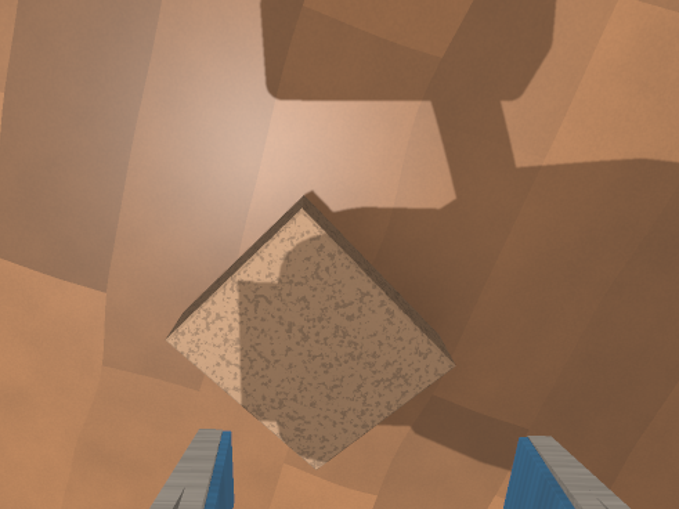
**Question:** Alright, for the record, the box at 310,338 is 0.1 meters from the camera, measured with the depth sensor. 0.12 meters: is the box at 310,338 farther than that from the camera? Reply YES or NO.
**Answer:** NO

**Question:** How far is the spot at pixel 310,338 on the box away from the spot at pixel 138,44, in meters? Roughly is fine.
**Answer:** It comes to 0.07 meters.

